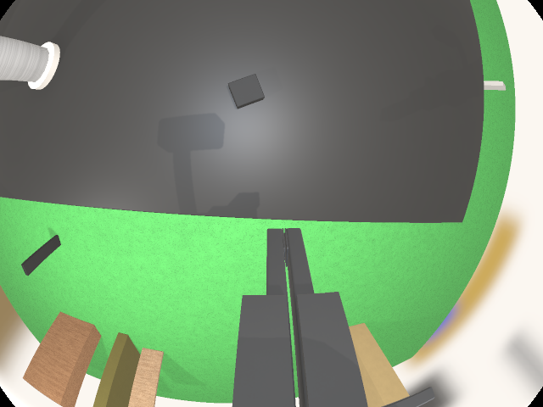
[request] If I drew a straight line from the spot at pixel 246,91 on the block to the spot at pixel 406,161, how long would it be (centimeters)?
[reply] 30
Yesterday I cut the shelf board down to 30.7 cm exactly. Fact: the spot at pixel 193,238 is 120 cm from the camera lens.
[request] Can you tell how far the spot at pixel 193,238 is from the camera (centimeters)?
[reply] 120
